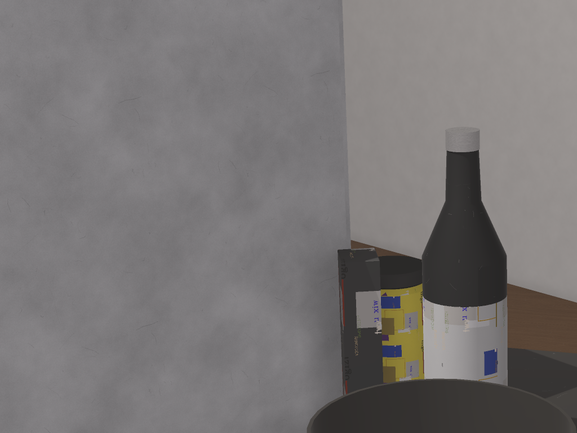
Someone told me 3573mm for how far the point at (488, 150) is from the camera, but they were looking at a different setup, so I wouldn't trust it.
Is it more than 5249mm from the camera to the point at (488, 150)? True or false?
False.
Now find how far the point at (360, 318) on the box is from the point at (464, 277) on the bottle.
118mm.
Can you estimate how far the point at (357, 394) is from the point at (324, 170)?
245mm.
